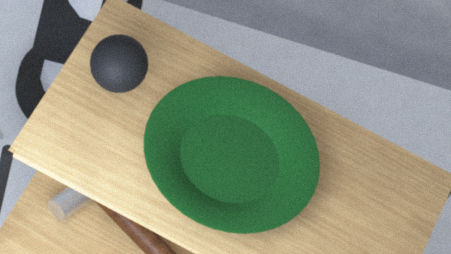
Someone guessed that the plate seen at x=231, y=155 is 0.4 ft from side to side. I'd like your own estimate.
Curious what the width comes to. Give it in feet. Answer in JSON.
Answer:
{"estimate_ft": 0.6}
